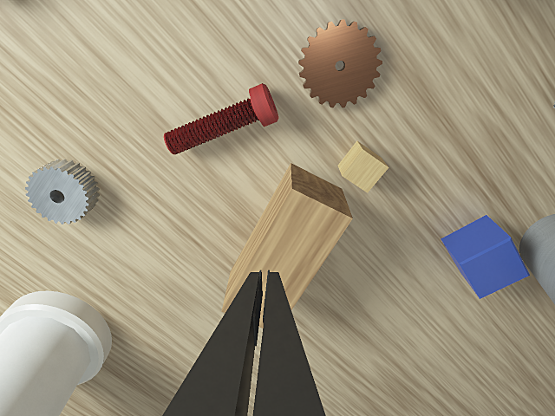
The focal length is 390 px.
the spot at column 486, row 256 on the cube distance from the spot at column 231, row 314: 8.3 inches
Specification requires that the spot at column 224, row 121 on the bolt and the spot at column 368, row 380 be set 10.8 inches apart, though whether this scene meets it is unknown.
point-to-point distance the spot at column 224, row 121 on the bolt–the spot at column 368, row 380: 10.5 inches
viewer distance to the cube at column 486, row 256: 10.1 inches
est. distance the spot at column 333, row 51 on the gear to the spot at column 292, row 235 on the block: 4.5 inches
